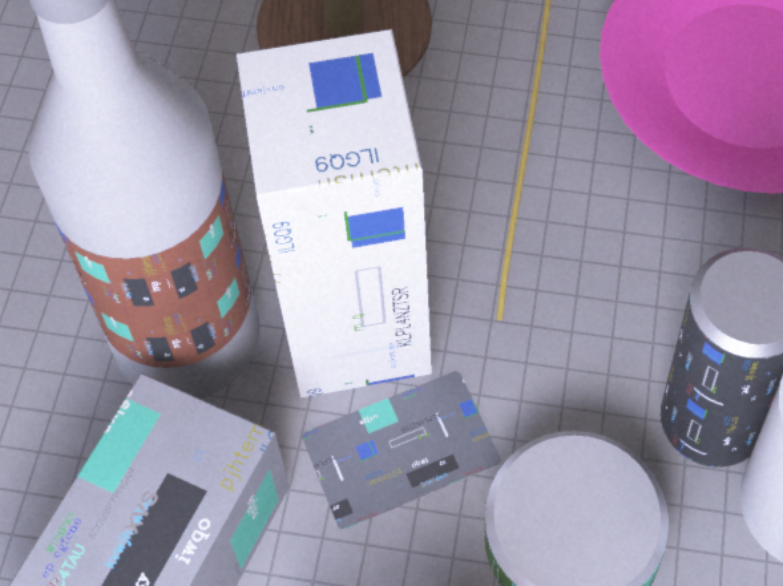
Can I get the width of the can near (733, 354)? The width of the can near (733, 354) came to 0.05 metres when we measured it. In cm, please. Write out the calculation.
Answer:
Actual size: about 5.0 cm (from the question)
There's nothing to calculate: the width is 5.0 cm.
